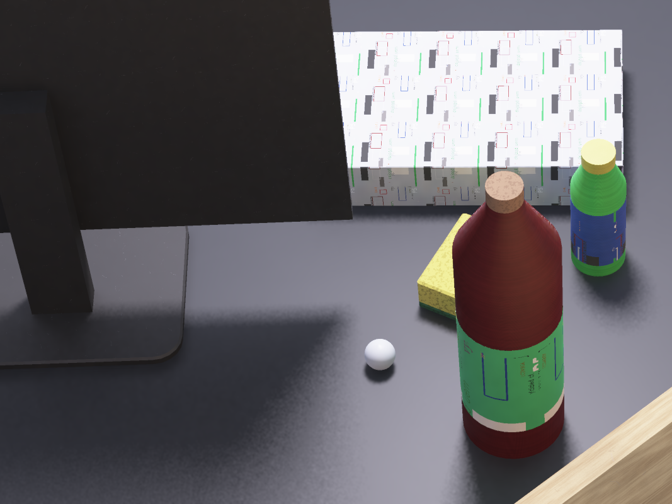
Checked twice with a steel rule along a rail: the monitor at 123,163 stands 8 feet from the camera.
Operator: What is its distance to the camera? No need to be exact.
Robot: Using the given value, 8 feet.
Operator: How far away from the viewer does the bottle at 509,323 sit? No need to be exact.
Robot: That's 7 feet.
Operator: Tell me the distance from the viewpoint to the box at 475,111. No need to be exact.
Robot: The depth is 9 feet.
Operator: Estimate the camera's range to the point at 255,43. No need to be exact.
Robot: The camera is 8 feet from the point at 255,43.
